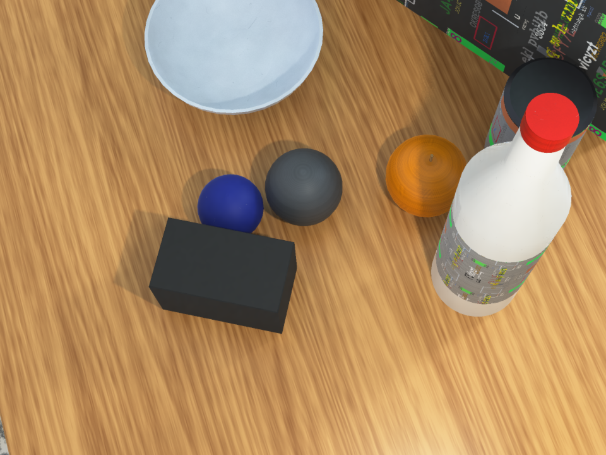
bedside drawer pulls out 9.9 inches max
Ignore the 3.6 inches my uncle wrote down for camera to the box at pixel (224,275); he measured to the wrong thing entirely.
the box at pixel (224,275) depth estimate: 29.6 inches.
